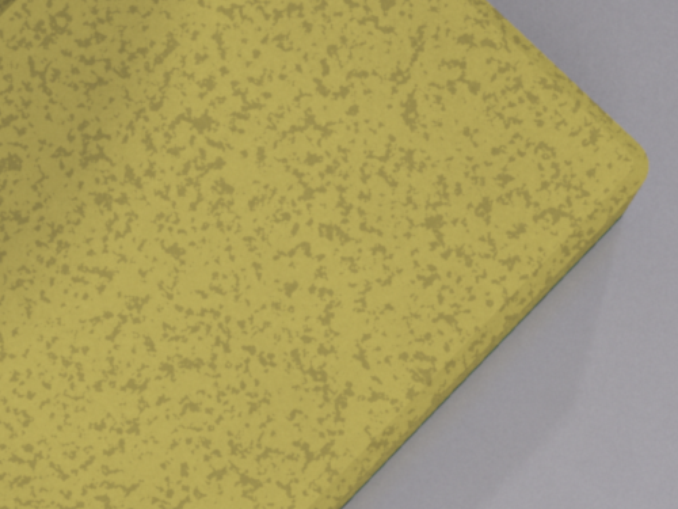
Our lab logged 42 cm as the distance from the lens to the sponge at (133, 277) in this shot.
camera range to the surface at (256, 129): 42 cm
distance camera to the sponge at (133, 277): 42 cm
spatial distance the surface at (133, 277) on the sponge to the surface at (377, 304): 2 cm
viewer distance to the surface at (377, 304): 42 cm
